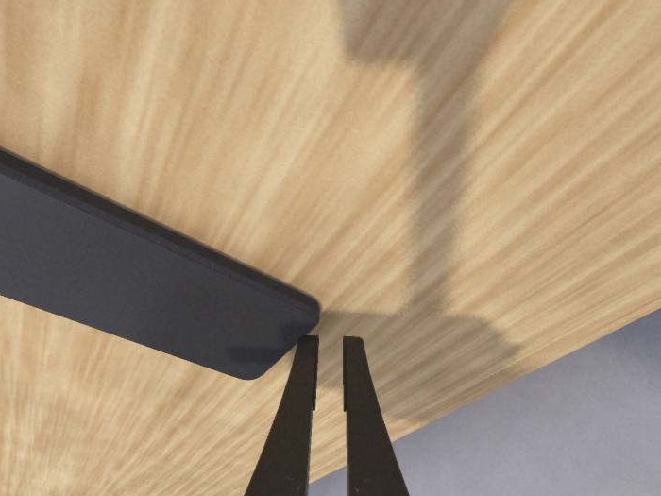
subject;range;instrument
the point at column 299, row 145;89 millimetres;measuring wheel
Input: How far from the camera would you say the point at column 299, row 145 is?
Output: 89 millimetres
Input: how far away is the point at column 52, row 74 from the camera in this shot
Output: Approximately 80 millimetres
